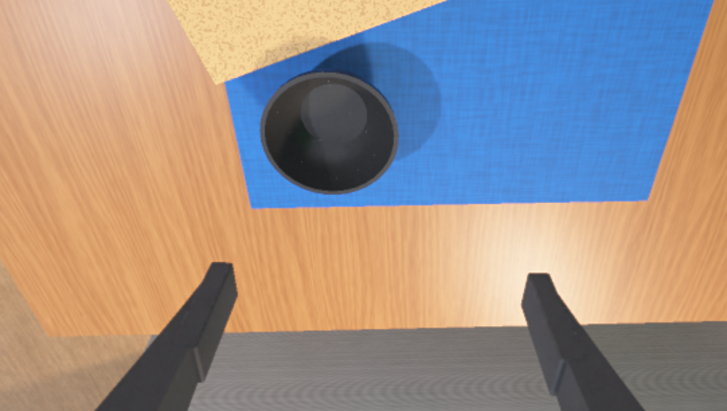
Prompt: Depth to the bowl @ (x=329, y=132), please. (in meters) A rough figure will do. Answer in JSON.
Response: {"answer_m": 0.33}

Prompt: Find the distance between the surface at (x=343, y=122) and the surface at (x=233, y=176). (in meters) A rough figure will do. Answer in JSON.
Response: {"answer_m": 0.1}

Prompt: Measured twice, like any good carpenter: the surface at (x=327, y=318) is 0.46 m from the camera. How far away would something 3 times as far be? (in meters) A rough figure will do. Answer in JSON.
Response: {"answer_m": 1.38}

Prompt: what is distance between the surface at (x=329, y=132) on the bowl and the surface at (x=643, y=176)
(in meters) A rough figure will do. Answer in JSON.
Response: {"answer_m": 0.24}

